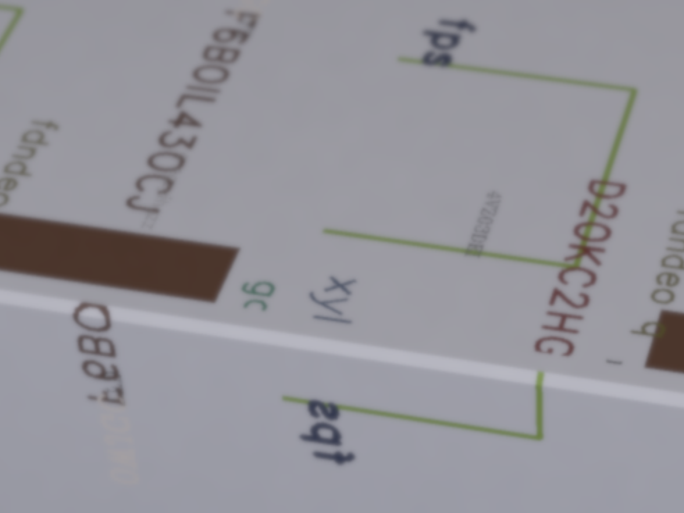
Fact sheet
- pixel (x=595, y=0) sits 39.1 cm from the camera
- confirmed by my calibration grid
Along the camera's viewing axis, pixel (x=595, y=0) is 39.1 cm out.
